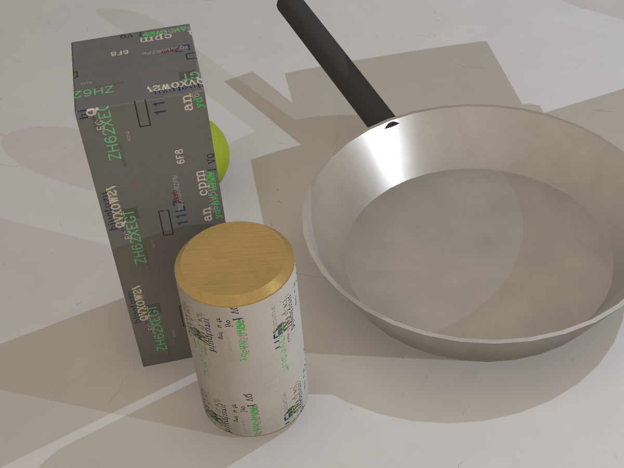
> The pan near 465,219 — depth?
73.8 centimetres
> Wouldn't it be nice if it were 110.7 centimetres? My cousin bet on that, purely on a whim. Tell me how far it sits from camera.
73.8 centimetres
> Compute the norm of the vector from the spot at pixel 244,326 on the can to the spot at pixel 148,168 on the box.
10.1 centimetres
